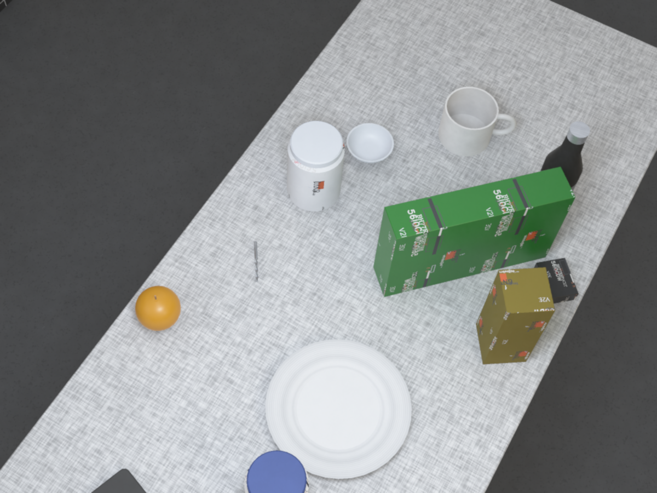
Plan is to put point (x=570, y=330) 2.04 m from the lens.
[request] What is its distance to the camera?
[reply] About 2.31 m.
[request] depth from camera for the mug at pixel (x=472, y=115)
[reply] Somewhere near 1.74 m.
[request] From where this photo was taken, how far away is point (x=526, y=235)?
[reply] Estimated at 1.51 m.
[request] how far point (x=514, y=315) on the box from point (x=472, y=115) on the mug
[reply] About 0.5 m, straight-line.
